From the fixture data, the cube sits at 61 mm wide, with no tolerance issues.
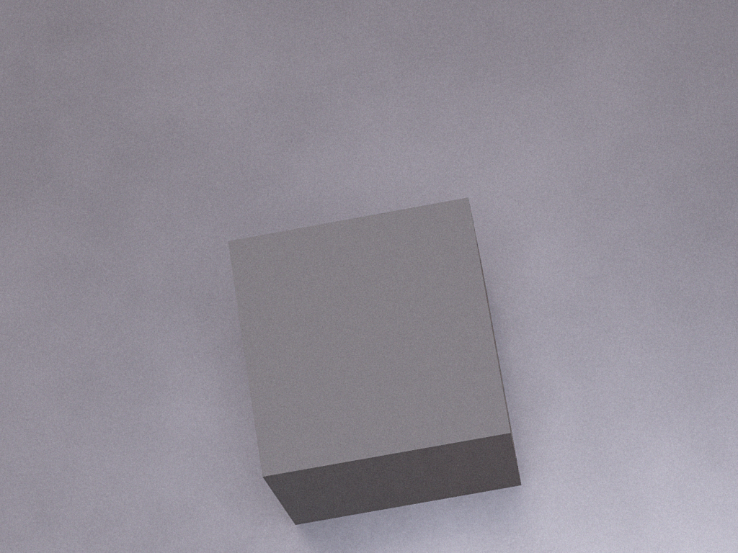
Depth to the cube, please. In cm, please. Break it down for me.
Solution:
Actual size = 6.1 cm, as given
Endpoints: (249, 385), (495, 341)
Apparent size = √((495 - 249)² + (385 - 341)²) = 250 px
Focal length ≈ 2440 px
Distance from the camera = focal length · actual size / apparent size = 2440 · 6.1 / 250 = 59.5 cm
